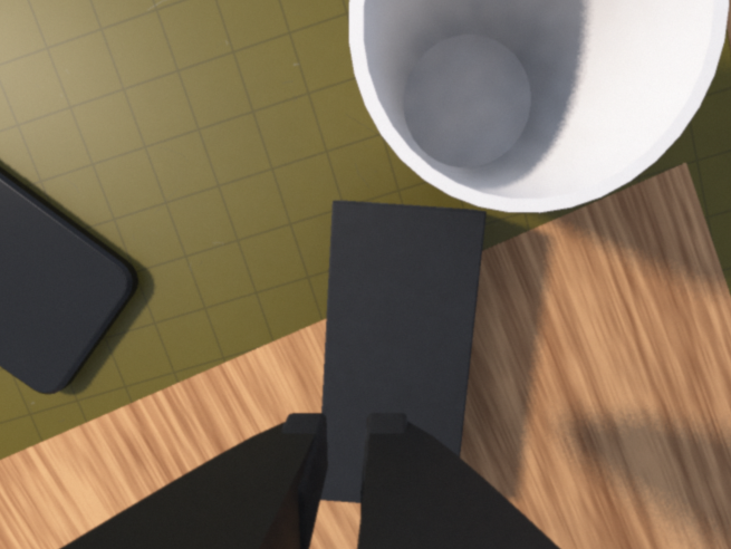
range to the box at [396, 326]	17 cm
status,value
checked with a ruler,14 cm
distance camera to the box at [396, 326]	14 cm
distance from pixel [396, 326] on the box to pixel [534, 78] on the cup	9 cm
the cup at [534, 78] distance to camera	14 cm
